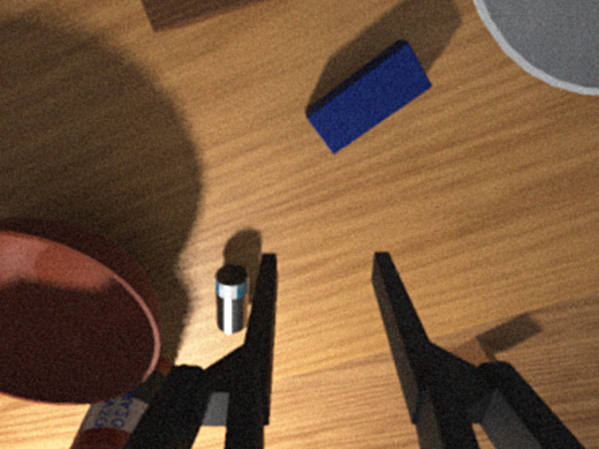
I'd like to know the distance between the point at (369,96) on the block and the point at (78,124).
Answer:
~0.181 m
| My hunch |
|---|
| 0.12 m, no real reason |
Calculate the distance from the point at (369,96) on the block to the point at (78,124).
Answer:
~0.181 m
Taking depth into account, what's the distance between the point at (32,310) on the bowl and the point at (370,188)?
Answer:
~0.283 m
